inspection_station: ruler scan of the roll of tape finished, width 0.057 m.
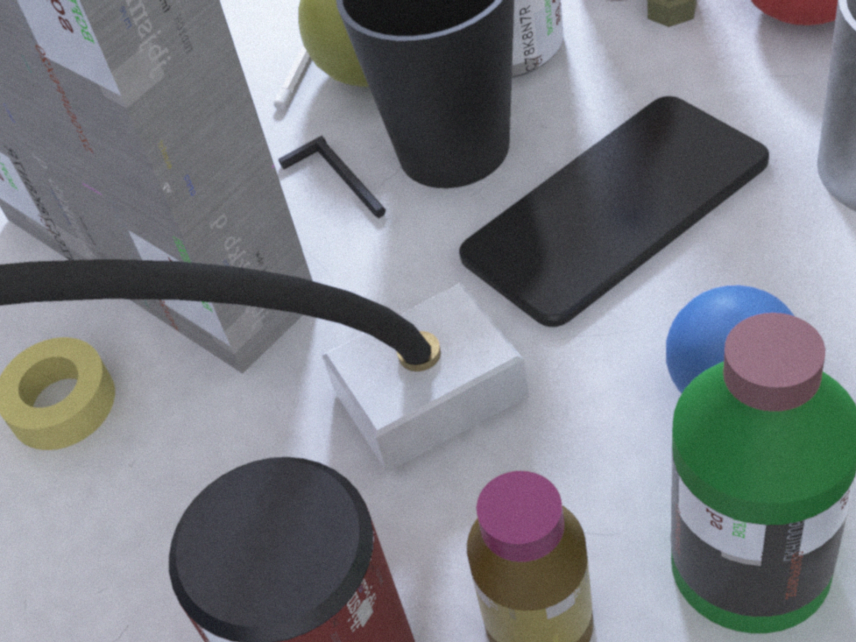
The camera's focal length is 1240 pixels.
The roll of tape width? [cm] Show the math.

Physical size = 5.7 cm (your figure)
No estimate is needed, so the answer is 5.7 cm.
